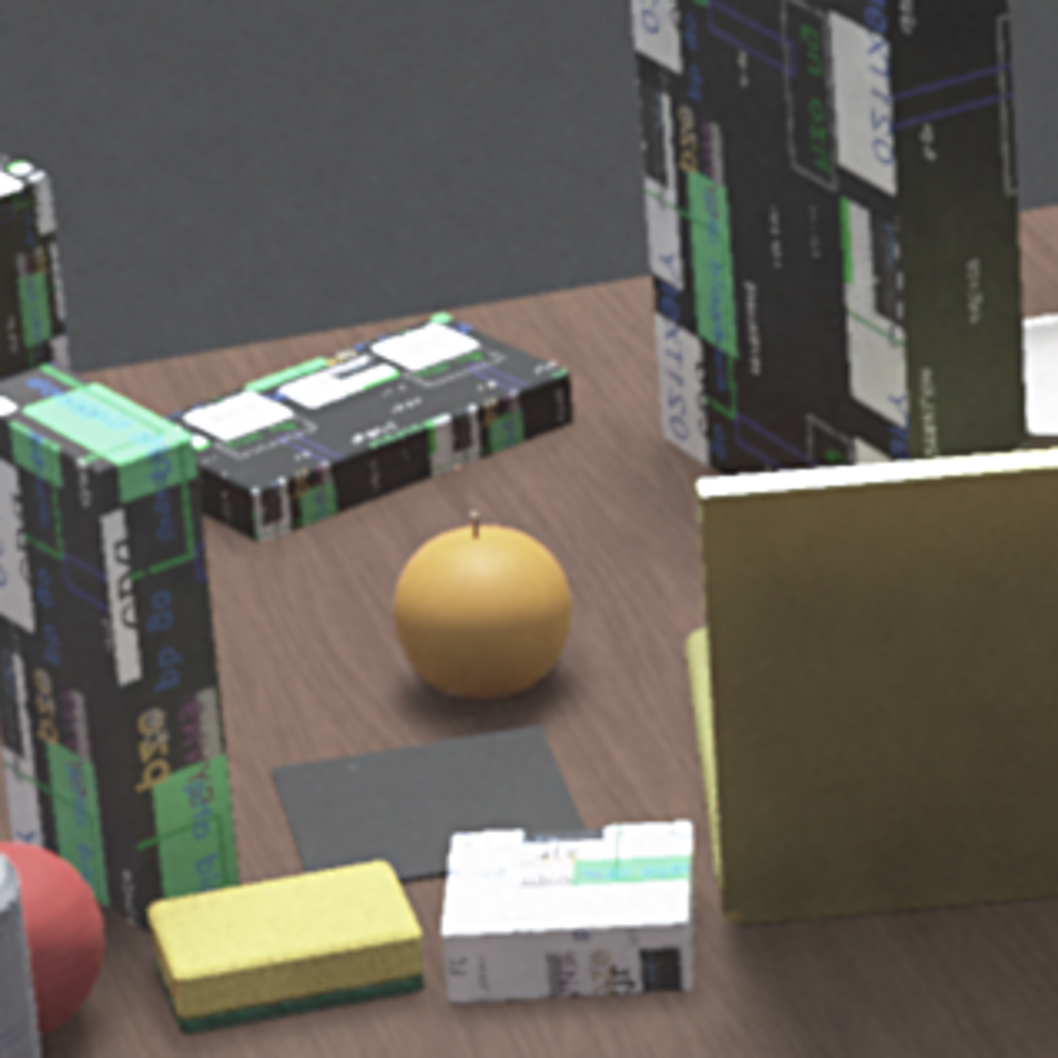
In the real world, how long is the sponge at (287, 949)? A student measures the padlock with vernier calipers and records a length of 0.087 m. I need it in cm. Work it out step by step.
Distance from the camera ~ 226.3 cm
Edge pixels: (159, 971), (414, 925)
Apparent span = sqrt((414 - 159)**2 + (971 - 925)**2) = 259 px
Focal length ~ 6560 px
Actual span = distance from the camera * apparent span / focal length = 226.3 * 259 / 6560 = 8.9 cm
